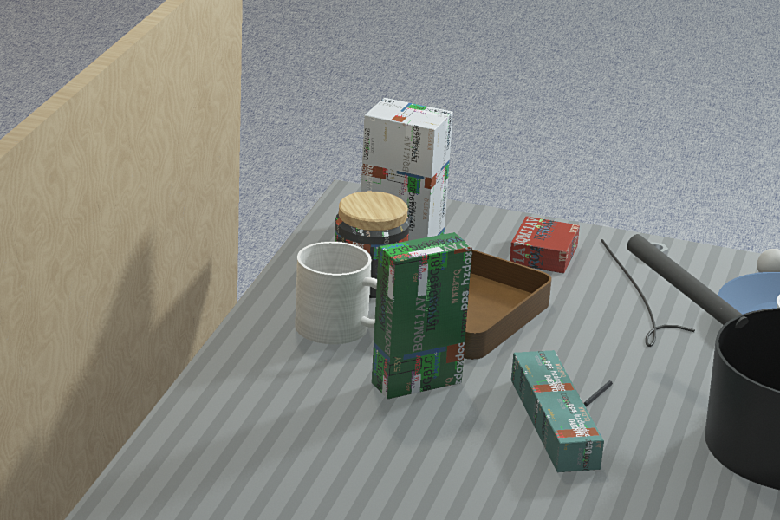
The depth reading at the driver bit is 2.33 m.
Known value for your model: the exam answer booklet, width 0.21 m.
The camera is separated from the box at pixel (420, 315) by 2.27 m.
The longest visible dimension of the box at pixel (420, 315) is 0.18 m.
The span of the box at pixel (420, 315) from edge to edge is 0.1 m.
